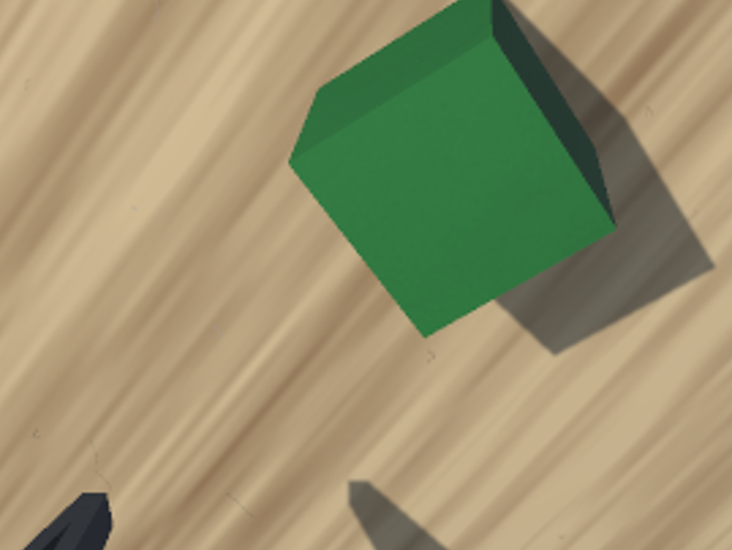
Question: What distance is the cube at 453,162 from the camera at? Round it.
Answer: 5 inches.

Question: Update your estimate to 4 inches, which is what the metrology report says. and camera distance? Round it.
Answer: 4 inches.

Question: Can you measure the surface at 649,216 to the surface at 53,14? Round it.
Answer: 3 inches.

